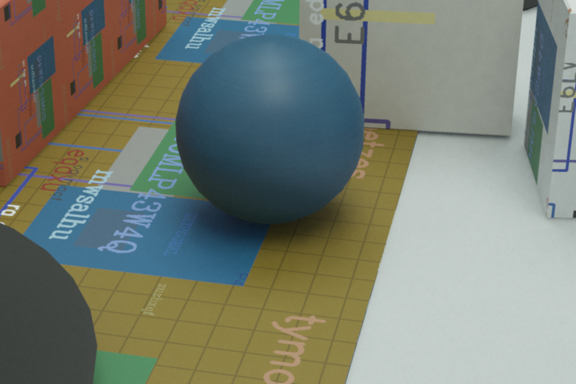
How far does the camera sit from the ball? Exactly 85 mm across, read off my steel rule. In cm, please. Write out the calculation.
Actual size ≈ 8.5 cm (your figure)
Endpoints: (203, 62), (336, 195)
Apparent size = √((336 − 203)² + (195 − 62)²) = 188 px
Focal length ≈ 1400 px
Depth = focal length × actual size ÷ apparent size = 1400 × 8.5 ÷ 188 = 63.3 cm
